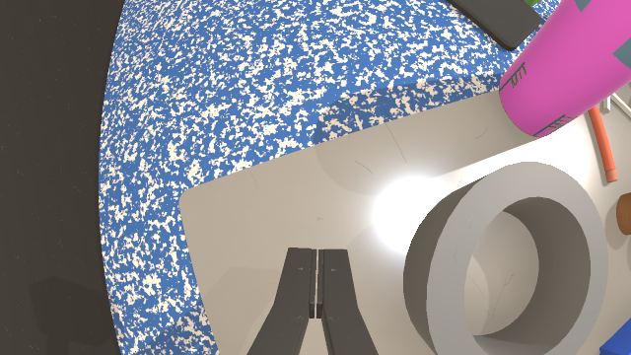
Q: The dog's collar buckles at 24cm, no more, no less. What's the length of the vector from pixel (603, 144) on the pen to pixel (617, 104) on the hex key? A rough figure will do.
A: About 6cm.
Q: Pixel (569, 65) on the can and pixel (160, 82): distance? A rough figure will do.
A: About 26cm.
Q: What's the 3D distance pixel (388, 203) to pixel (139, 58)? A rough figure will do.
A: About 23cm.
